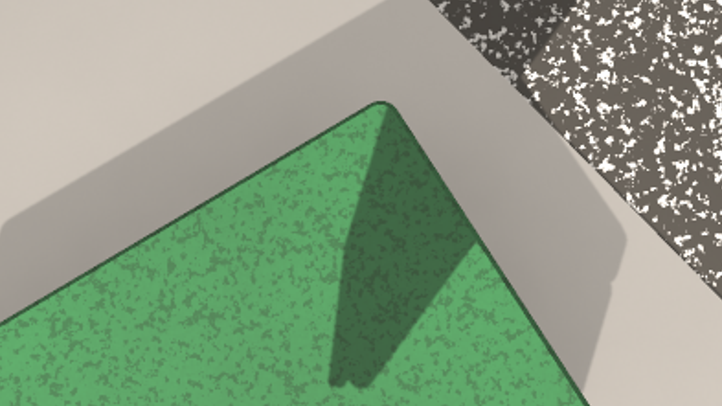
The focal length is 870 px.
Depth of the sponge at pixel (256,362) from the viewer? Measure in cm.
14
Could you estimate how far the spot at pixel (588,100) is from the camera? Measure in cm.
17.5
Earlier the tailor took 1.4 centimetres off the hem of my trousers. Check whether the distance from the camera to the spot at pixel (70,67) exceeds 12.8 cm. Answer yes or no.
yes
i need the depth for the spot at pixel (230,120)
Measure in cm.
17.6
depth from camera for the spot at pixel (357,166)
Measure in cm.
14.6
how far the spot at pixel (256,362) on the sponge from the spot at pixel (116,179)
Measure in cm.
5.7
